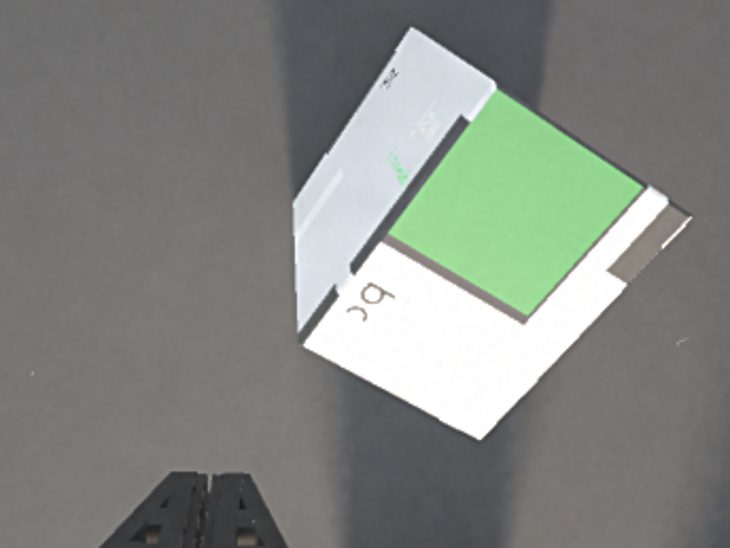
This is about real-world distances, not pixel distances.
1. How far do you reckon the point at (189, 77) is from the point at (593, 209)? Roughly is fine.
That's roughly 12 cm.
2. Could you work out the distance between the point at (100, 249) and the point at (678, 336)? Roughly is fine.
~20 cm
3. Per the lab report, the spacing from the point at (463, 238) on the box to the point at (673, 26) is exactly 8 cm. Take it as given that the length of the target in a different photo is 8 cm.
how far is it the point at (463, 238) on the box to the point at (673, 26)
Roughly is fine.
I'll go with the given 8 cm.
